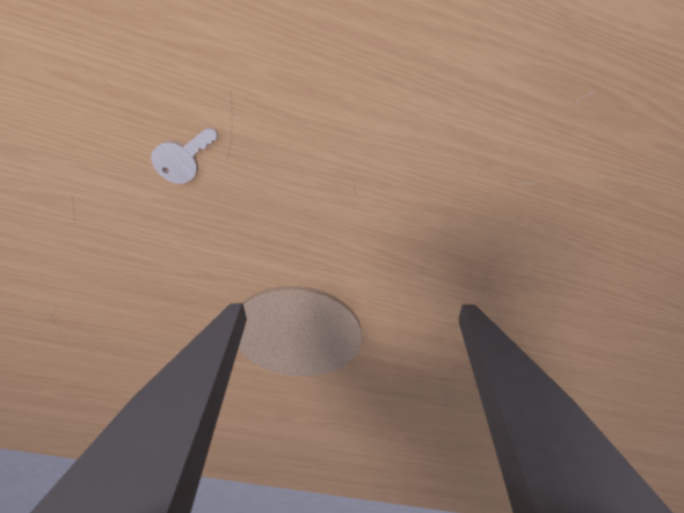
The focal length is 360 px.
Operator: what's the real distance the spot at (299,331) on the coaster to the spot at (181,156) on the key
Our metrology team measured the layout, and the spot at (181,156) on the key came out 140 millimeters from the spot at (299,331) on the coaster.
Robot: 140 millimeters
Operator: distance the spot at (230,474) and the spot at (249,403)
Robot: ~153 millimeters
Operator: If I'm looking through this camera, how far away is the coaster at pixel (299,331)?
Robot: ~261 millimeters
